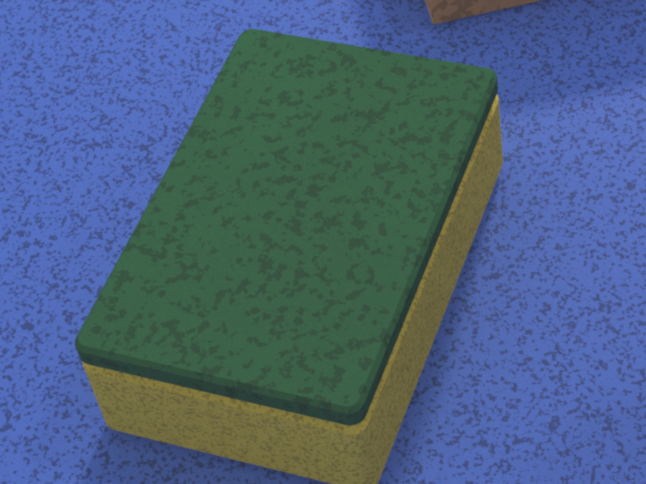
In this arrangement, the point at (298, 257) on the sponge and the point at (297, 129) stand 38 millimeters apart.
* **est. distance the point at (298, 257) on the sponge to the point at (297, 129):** 38 millimeters
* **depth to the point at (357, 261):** 377 millimeters
